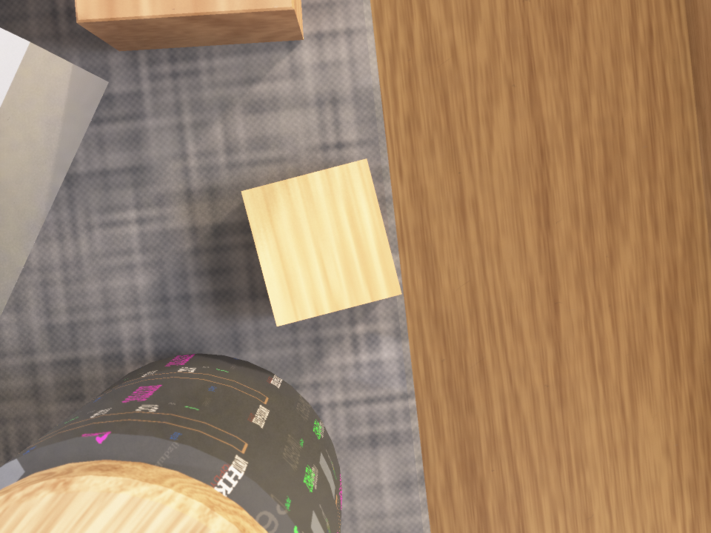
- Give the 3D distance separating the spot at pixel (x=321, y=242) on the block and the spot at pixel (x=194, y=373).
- They're about 4.4 cm apart.
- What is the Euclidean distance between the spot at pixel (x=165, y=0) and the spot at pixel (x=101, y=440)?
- 10.8 cm
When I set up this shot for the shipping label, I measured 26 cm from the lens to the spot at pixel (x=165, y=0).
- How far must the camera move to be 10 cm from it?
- That would be 16 cm.
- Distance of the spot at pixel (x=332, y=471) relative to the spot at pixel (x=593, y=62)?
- Straight line: 101.2 cm.
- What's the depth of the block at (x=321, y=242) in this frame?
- That's 28.3 cm.
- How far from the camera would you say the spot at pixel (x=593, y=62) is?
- That's 122.3 cm.
